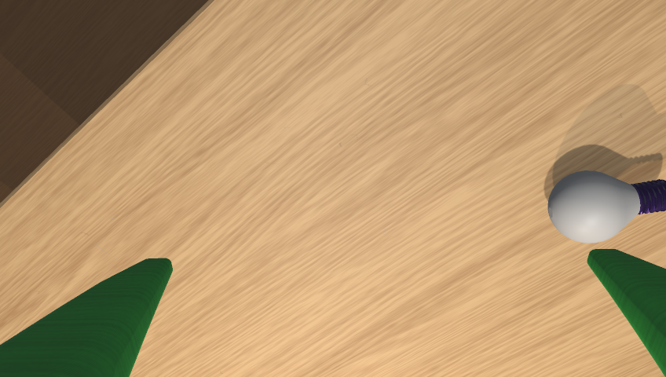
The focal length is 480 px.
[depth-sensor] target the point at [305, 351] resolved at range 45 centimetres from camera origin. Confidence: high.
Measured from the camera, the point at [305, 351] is 45 centimetres away.
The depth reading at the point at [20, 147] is 153 centimetres.
